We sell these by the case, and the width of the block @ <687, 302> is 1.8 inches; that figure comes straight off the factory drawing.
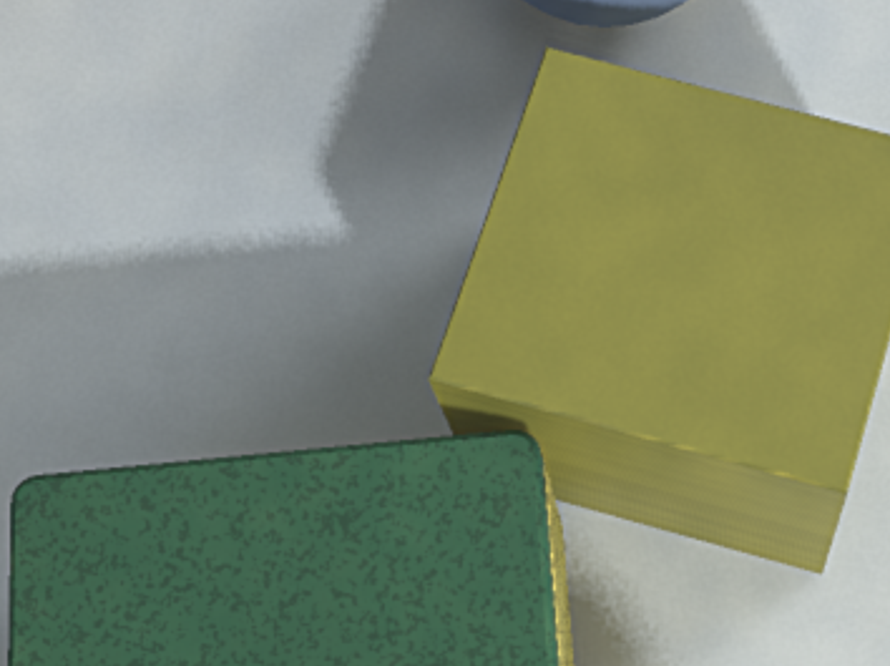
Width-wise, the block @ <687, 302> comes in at 1.8 inches.
